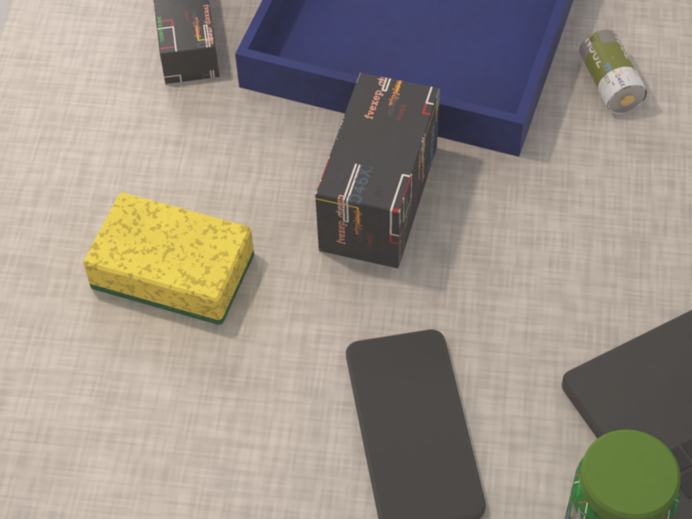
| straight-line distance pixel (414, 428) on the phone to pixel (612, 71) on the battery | 33.9 cm |
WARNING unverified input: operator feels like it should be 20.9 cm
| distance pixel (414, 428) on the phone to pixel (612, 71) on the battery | 33.9 cm |
